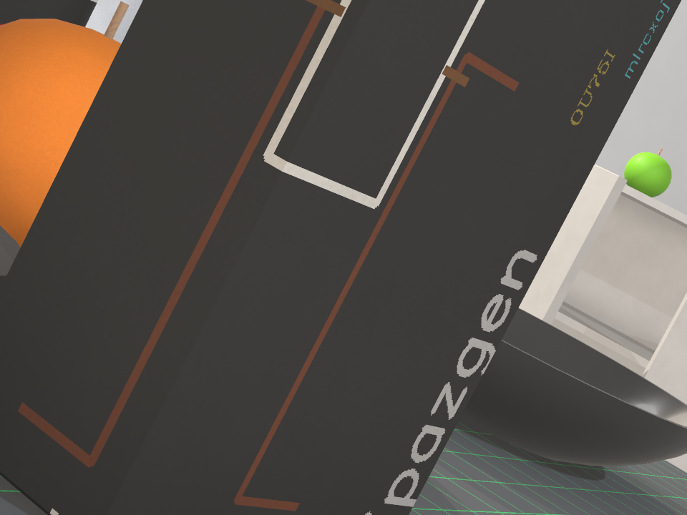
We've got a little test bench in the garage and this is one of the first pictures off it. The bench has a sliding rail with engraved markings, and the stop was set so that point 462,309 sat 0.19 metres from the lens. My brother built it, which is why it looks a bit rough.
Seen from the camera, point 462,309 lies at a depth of 0.19 metres.
